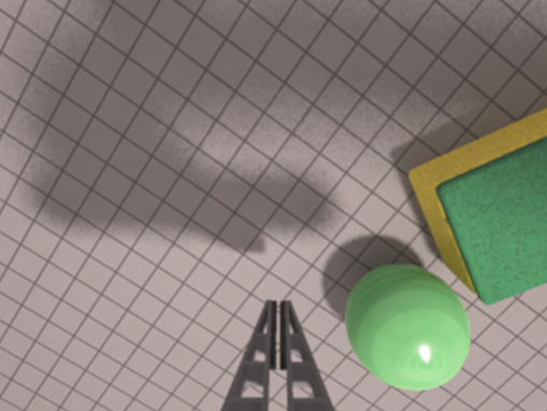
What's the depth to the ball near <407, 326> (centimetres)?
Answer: about 14.3 centimeters
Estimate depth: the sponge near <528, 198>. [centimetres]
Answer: about 13.9 centimeters
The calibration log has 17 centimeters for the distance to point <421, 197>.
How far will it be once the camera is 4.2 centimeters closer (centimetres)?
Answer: 12.8 centimeters
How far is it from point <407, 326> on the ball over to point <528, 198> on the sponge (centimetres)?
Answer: about 7.2 centimeters
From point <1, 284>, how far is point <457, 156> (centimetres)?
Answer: about 26 centimeters
